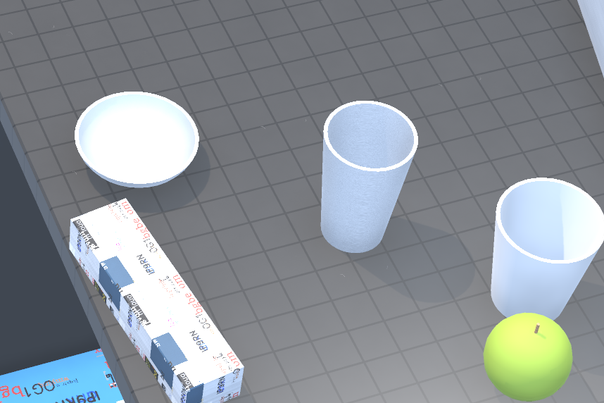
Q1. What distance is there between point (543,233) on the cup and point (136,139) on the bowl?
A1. 0.34 m

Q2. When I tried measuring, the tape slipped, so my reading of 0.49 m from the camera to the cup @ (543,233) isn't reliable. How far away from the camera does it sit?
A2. 1.69 m

